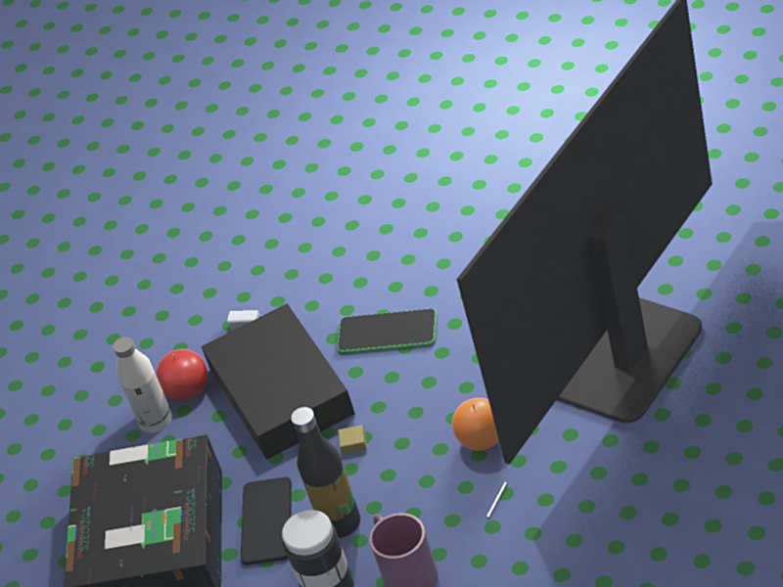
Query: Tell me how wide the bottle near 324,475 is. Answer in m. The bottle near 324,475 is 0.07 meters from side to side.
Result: It's 0.07 meters, as stated.
